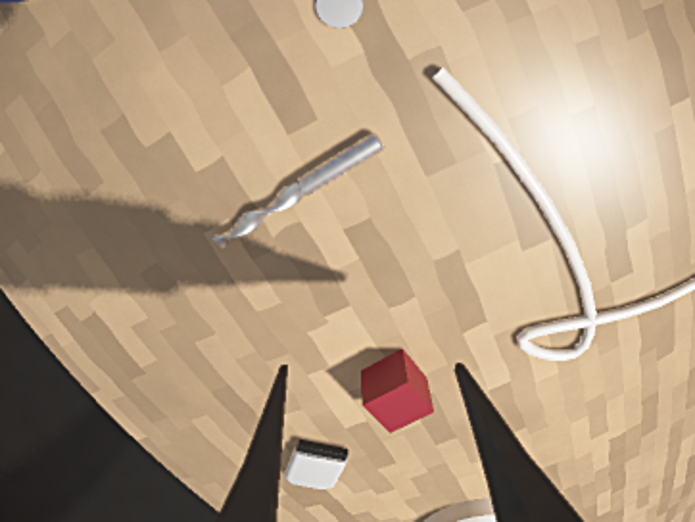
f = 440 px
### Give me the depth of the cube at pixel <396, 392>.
21.8 cm.

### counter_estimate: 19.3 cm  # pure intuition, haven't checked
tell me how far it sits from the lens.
21.8 cm.

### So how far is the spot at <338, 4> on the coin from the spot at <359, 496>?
32.1 cm.

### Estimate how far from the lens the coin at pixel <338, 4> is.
15.9 cm.

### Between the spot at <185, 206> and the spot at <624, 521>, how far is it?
52.2 cm.

